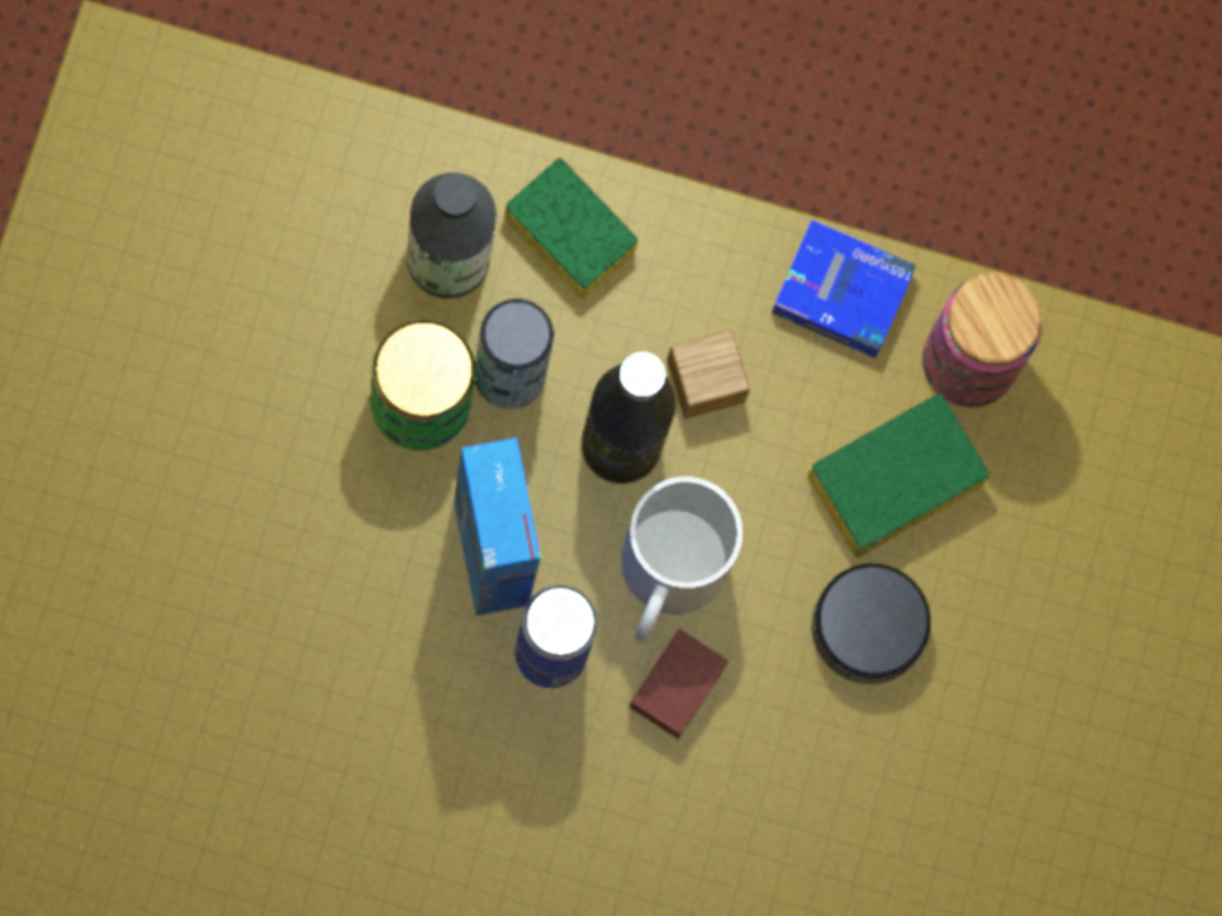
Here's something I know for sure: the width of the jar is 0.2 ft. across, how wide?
0.2 ft
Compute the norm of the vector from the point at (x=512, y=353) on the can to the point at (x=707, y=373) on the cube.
0.5 ft
